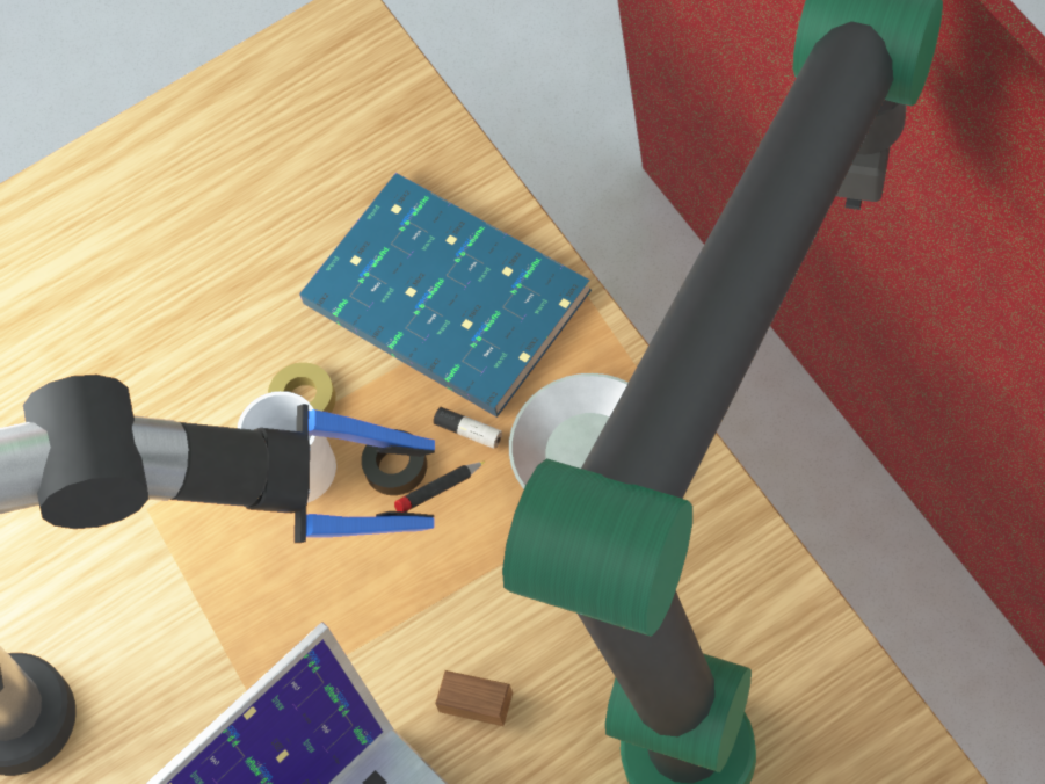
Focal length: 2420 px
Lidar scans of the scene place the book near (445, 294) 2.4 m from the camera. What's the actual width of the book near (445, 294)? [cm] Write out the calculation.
Distance = 240.0 cm (given)
Opposite edges: (404, 362), (485, 222)
Size in pixels = √((485 - 404)² + (362 - 222)²) = 162 px
True size = distance × size in pixels / focal length = 240.0 × 162 / 2420 = 16.1 cm
